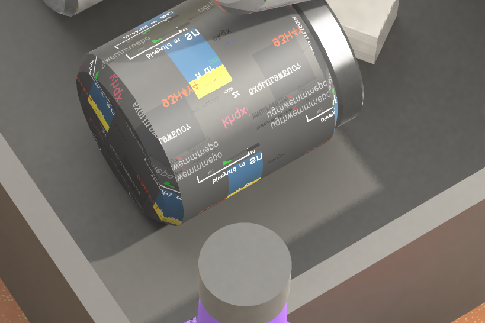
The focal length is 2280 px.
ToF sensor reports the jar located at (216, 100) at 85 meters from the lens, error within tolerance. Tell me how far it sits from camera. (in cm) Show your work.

85 meters can't be right, so I'll go by the picture.
Real size ≈ 13.0 cm
Edges: (103, 155), (341, 28)
Size in pixels = √((341 - 103)² + (155 - 28)²) = 270 px
Depth = focal length × real size / size in pixels = 2280 × 13.0 / 270 = 109.8 cm
